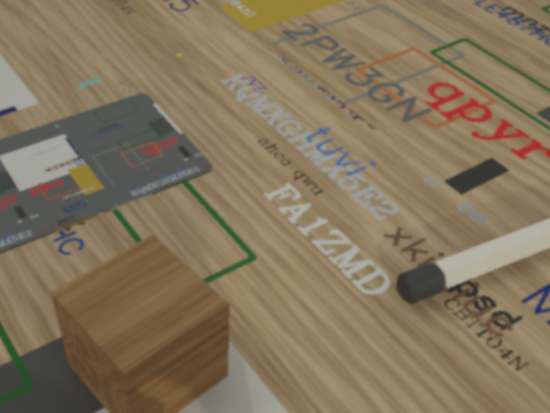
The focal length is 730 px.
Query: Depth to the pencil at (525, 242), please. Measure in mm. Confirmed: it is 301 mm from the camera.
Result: 301 mm
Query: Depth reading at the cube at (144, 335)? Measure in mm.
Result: 220 mm
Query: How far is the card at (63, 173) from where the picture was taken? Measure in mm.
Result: 332 mm
